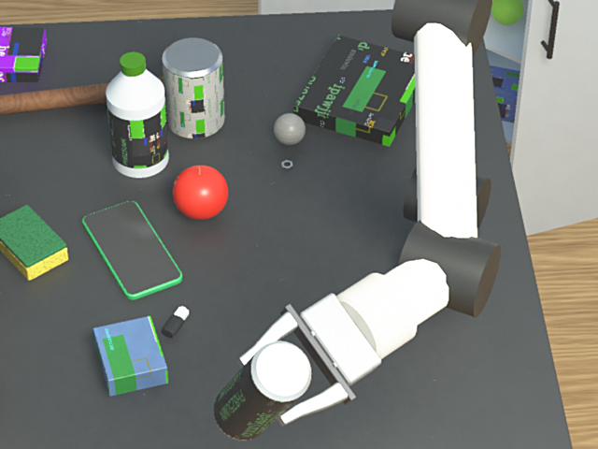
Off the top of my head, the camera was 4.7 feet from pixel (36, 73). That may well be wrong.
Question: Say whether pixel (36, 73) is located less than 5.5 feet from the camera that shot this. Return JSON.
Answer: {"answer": false}

